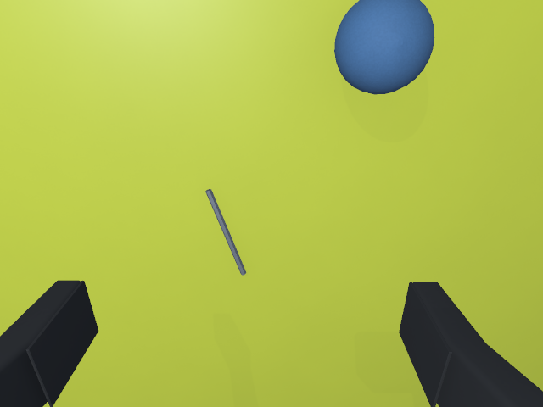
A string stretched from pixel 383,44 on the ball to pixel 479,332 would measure 20.8 cm.
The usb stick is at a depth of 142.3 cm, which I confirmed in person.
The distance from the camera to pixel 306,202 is 19.3 cm.
